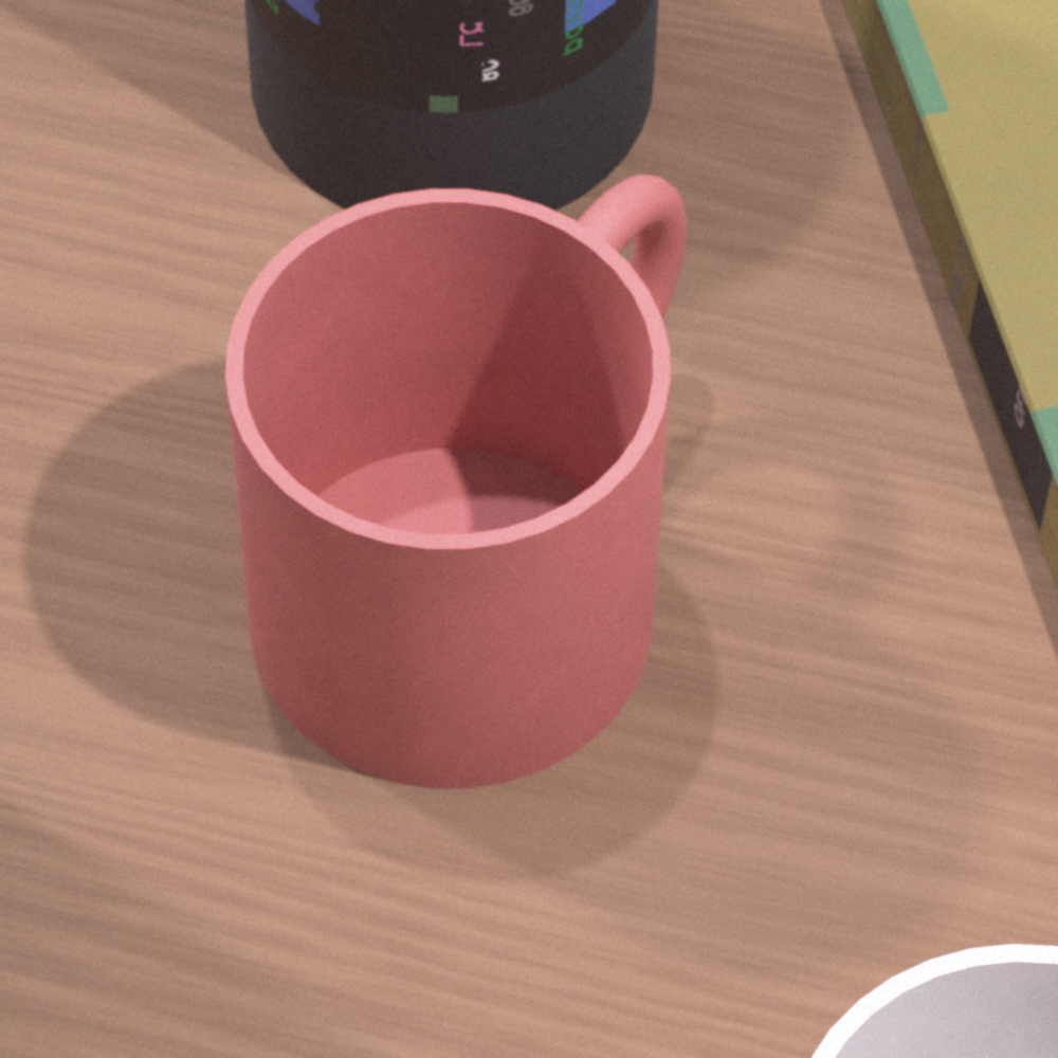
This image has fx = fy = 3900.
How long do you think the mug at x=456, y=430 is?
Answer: 115 mm
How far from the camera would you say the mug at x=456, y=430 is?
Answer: 785 mm
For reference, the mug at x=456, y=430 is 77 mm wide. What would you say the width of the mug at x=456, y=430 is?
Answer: 77 mm
